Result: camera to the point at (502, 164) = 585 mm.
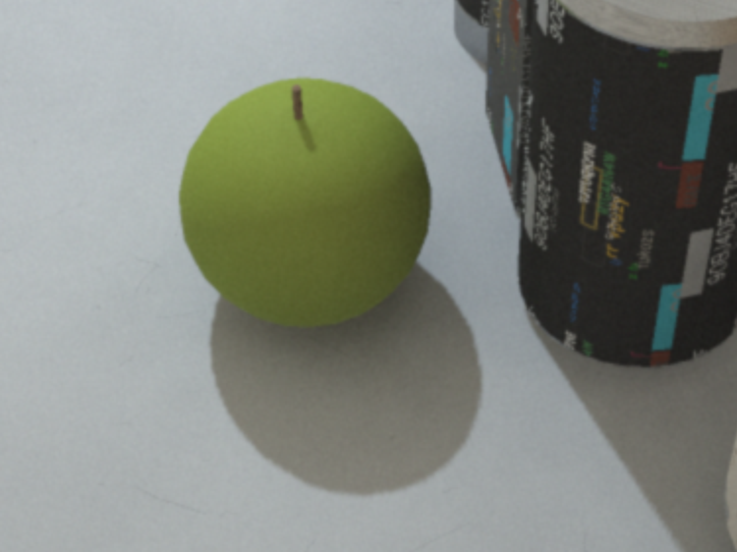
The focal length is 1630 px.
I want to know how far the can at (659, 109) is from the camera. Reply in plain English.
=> That's 436 mm.
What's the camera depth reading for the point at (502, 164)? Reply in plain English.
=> The depth is 585 mm.
